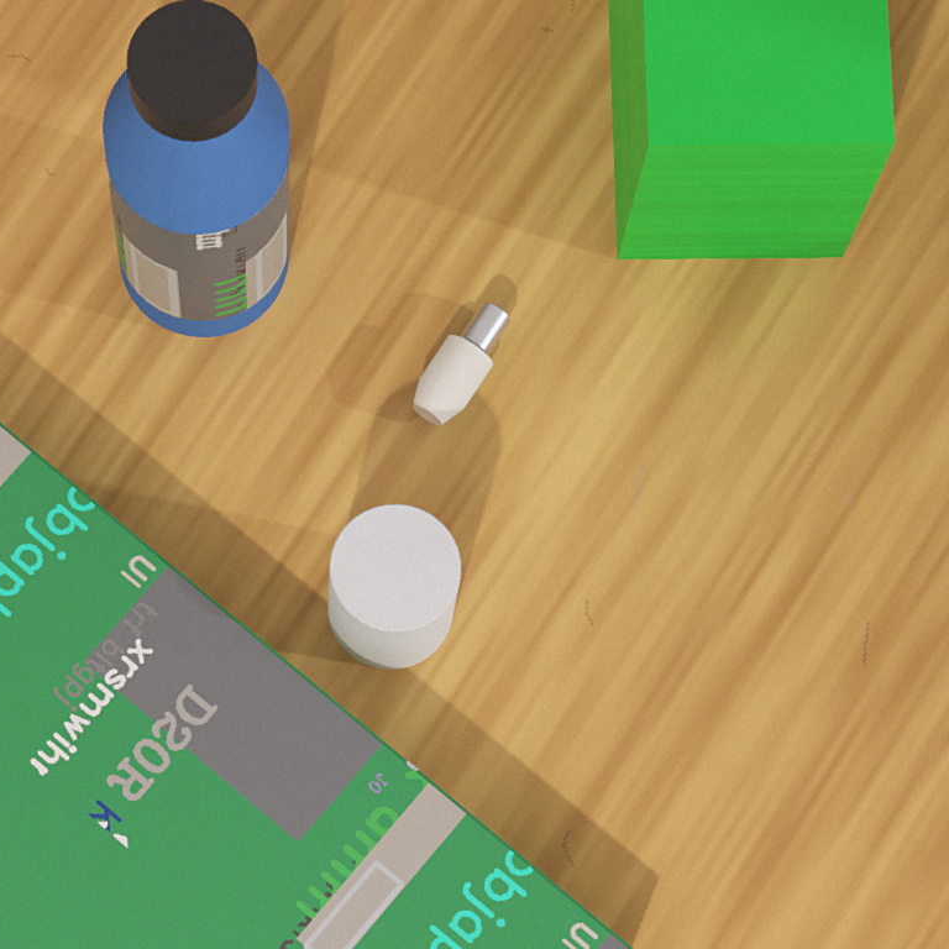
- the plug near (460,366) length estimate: 0.036 m
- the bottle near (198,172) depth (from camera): 0.885 m
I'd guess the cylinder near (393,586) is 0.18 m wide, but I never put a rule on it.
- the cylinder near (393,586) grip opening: 0.032 m
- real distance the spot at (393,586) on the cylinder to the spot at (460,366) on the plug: 0.075 m
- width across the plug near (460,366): 0.014 m
